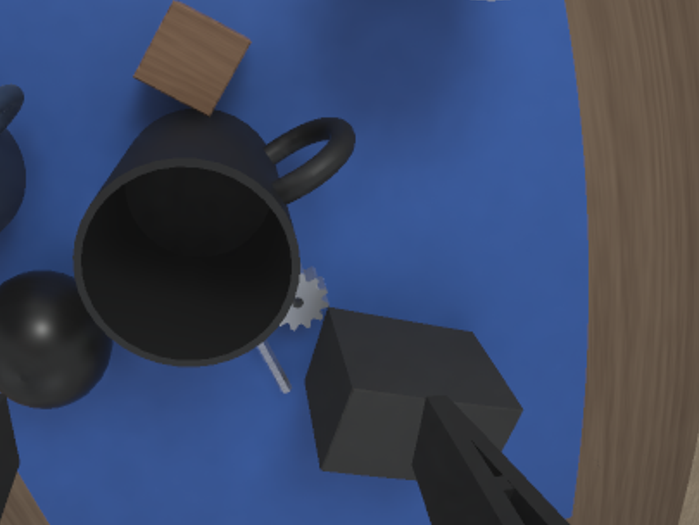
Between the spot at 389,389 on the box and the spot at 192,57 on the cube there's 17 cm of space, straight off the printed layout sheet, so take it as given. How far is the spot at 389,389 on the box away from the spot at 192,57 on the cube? 17 cm
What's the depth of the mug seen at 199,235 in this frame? 30.9 cm
